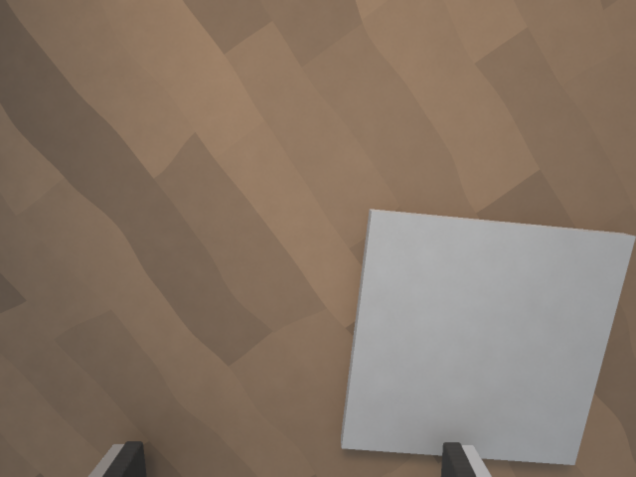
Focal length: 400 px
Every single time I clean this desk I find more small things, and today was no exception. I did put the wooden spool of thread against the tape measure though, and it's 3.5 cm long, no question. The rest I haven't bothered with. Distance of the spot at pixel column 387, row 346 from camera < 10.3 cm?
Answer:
No.
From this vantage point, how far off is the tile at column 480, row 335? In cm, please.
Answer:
14.3 cm.
